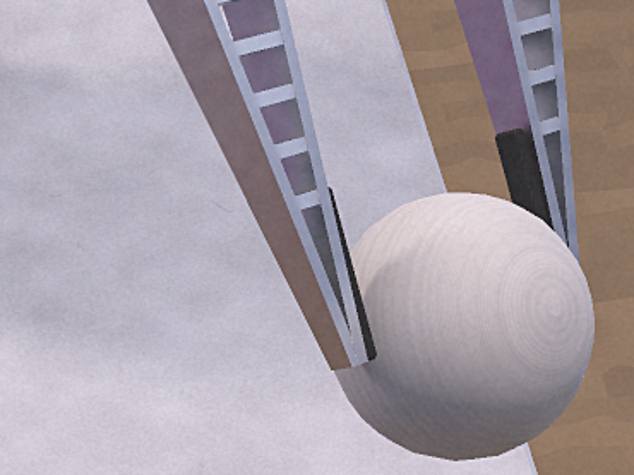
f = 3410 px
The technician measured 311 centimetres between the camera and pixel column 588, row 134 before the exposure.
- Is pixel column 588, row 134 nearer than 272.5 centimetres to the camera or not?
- no
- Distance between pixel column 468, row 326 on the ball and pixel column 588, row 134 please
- about 249 centimetres
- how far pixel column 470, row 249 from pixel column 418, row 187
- about 66 centimetres
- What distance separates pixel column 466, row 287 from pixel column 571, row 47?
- about 260.3 centimetres
